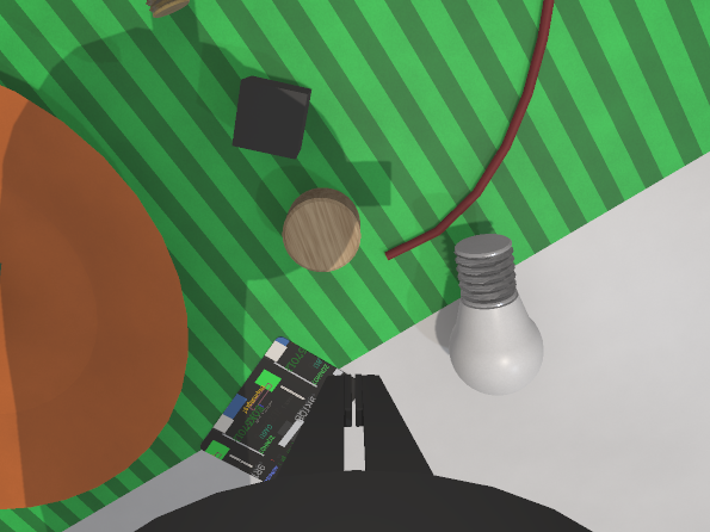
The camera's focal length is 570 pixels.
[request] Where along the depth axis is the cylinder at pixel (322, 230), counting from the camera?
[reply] 24.9 centimeters
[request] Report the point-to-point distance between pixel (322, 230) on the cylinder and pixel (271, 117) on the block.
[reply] 5.3 centimeters
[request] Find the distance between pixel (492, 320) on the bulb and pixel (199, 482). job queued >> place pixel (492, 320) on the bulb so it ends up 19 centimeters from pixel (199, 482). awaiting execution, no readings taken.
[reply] 19.7 centimeters
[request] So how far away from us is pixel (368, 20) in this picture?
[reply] 23.7 centimeters
